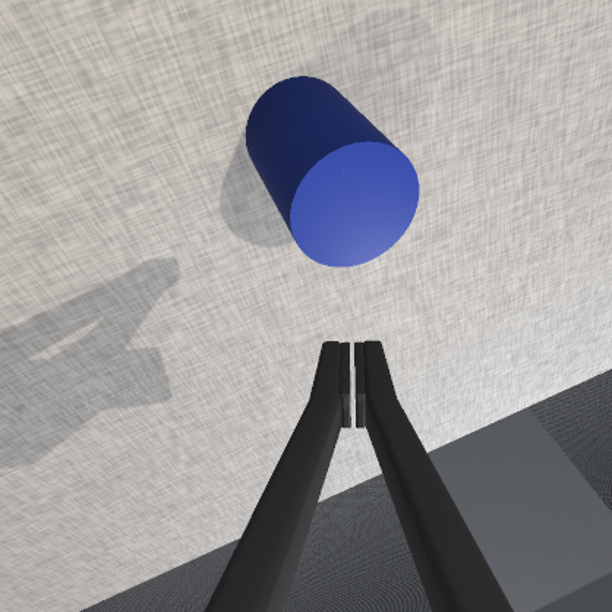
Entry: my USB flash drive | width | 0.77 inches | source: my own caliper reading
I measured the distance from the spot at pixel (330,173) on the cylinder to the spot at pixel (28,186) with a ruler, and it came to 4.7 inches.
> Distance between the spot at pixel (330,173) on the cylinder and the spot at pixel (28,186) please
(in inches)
4.7 inches.
